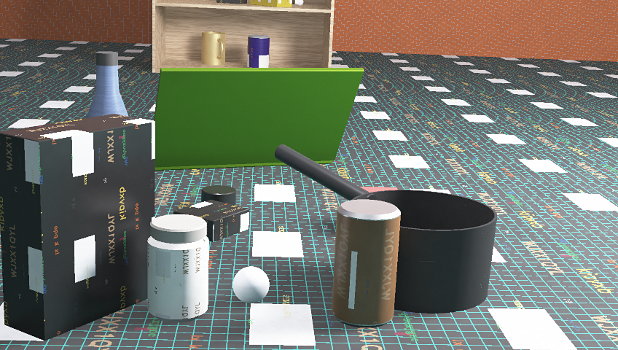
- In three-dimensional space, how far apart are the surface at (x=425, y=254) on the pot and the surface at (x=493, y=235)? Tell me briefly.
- Just about 9.7 centimeters.
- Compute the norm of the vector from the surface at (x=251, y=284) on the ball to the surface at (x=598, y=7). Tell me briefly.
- 326 centimeters or so.
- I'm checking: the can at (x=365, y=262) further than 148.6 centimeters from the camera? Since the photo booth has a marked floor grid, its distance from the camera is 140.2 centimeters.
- No.
